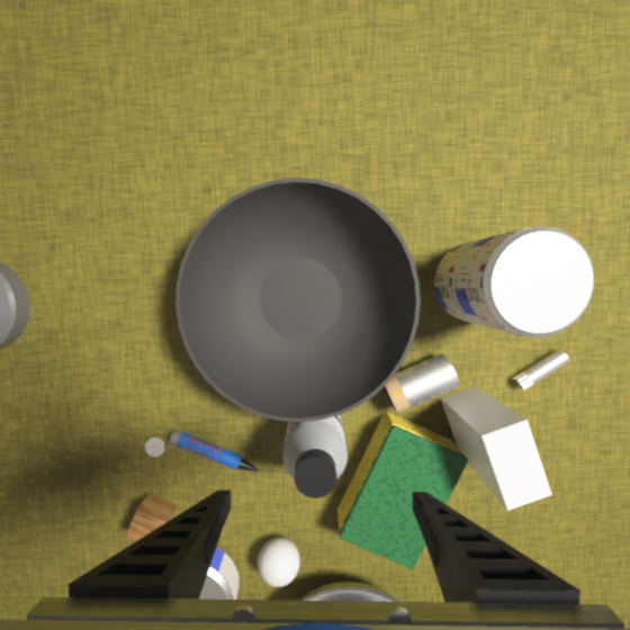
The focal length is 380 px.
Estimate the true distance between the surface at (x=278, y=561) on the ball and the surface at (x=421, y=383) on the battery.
20.7 cm.
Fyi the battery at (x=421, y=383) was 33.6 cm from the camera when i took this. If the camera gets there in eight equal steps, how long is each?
4.2 cm.
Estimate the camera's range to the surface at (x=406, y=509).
33.8 cm.
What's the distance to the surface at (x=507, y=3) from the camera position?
33.8 cm.
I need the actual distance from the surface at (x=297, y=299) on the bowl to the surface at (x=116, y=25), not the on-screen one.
29 cm.
